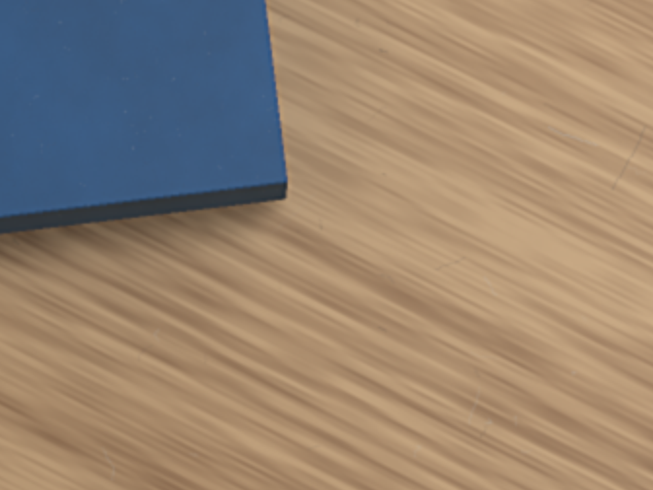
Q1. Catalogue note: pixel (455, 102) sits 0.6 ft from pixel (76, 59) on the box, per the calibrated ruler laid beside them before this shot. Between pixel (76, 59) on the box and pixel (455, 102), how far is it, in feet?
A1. 0.6 ft

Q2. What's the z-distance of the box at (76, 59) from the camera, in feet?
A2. 5.3 ft

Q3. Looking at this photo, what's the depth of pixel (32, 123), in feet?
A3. 5.2 ft

